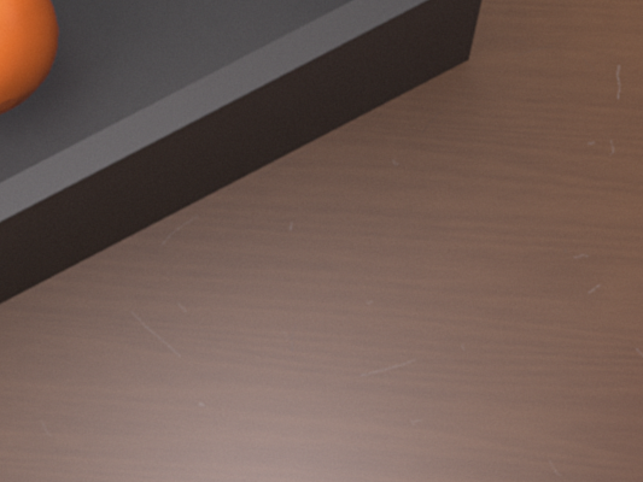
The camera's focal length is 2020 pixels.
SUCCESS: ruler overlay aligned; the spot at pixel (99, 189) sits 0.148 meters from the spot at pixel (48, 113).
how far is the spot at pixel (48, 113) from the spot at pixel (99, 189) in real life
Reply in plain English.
It's 0.148 meters, as stated.

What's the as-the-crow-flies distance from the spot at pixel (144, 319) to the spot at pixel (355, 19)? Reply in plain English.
I get 0.233 meters.

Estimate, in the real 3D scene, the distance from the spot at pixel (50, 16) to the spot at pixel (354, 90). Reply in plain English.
I get 0.169 meters.

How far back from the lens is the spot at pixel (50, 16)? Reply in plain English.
That's 1.085 meters.

